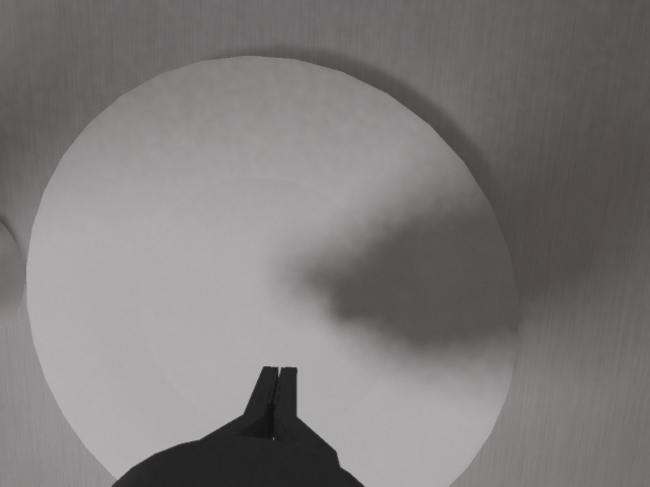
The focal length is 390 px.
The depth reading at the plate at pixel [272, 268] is 219 mm.
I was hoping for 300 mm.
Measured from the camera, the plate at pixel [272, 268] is 219 mm away.
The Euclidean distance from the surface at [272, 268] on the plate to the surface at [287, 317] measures 29 mm.
